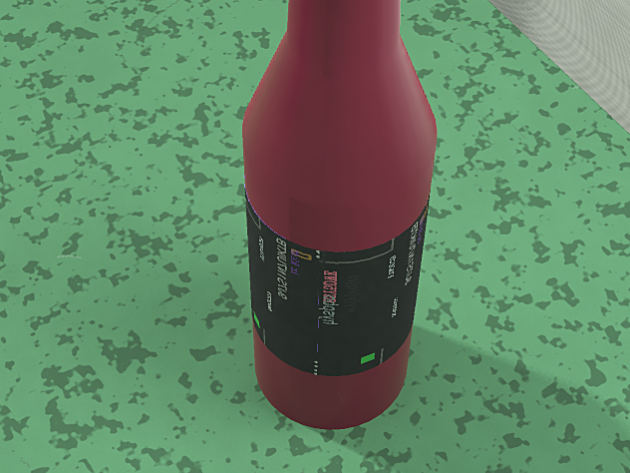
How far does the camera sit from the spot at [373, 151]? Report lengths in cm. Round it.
Somewhere near 37 centimeters.
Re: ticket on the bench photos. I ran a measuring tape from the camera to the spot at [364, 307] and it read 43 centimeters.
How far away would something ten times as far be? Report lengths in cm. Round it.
It works out to 430 centimeters.
